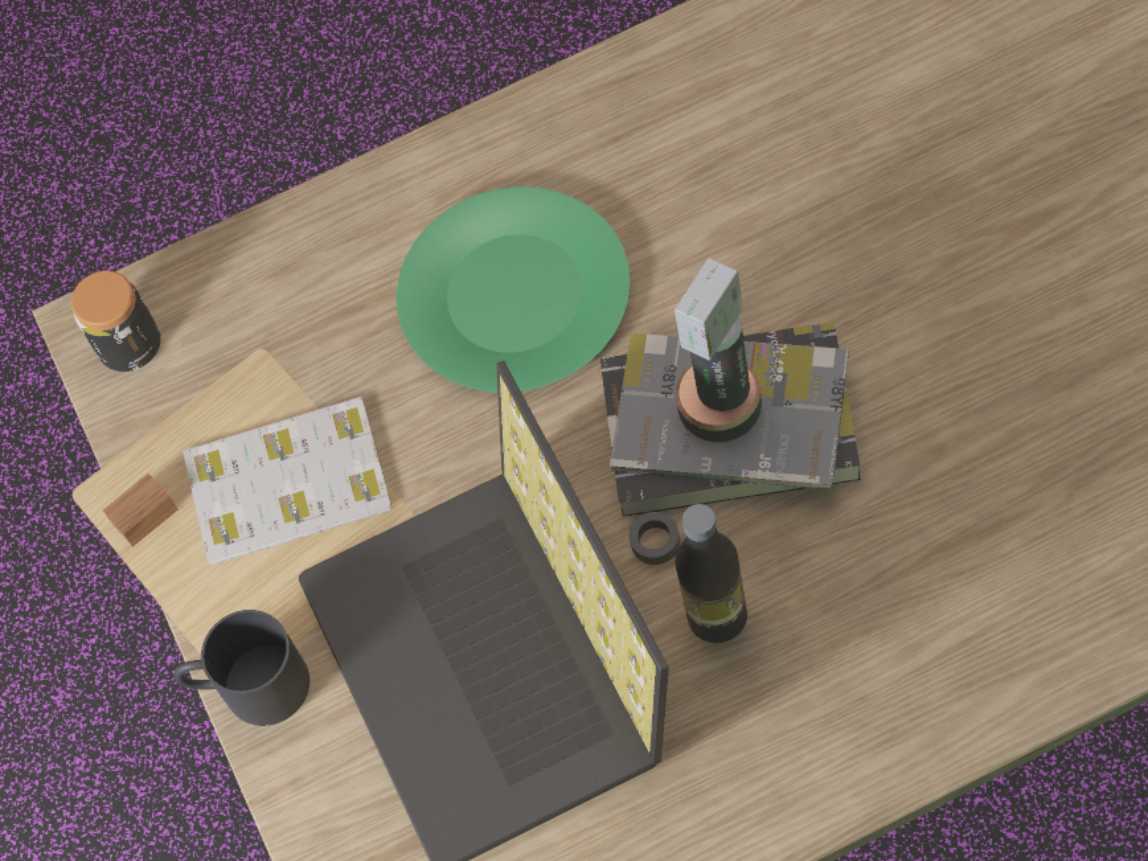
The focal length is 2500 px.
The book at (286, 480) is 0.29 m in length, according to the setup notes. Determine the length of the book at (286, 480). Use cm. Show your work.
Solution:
Physical size = 29.0 cm (your figure)
Answer: 29.0 cm
